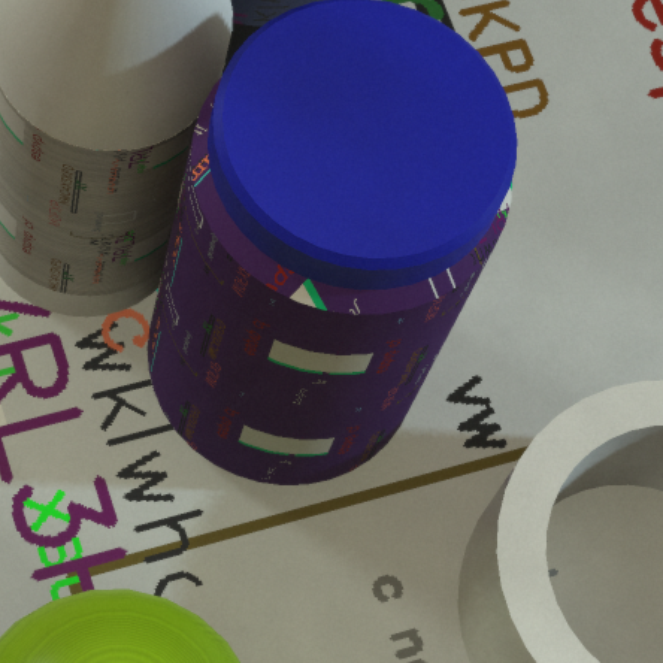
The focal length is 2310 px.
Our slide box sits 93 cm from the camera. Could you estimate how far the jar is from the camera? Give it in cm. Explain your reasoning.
Actual size ≈ 7.6 cm
Opposite edges: (186, 172), (461, 310)
Size in pixels = √((461 − 186)² + (310 − 172)²) = 308 px
Depth = focal length × actual size ÷ size in pixels = 2310 × 7.6 ÷ 308 = 57.0 cm
